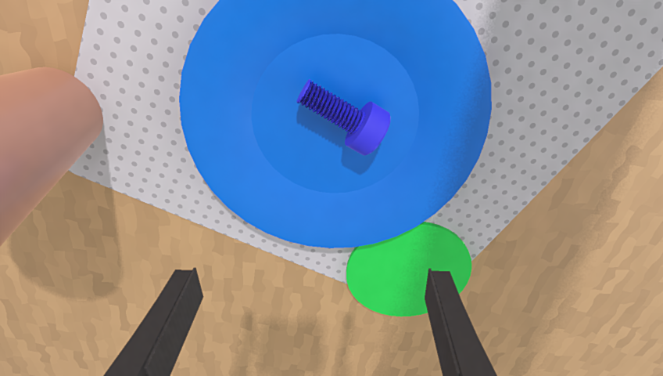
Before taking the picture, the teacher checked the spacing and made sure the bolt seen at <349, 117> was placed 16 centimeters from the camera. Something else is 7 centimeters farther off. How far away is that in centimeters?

It works out to 23 centimeters.

